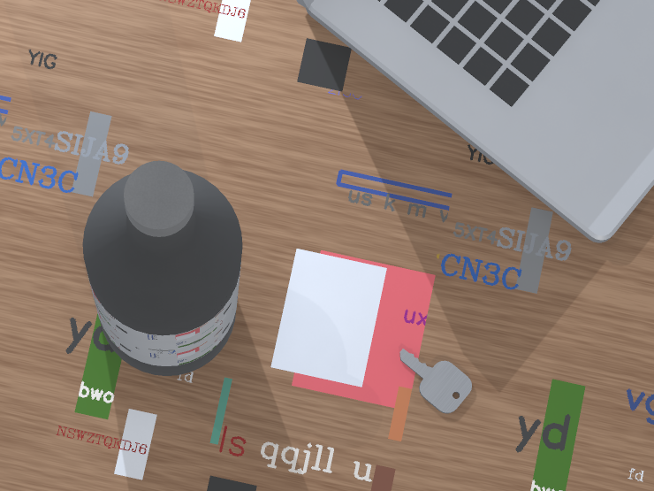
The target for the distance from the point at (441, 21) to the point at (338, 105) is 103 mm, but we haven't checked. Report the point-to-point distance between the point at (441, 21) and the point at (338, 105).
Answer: 75 mm
